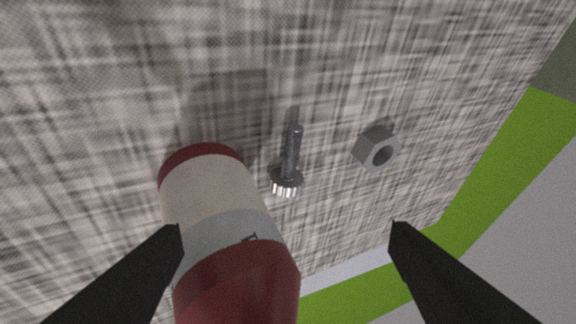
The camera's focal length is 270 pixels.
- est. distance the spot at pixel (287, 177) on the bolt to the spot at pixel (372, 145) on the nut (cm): 8.3
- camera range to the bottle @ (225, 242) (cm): 12.1
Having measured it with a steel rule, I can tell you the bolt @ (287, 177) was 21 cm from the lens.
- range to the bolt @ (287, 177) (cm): 21
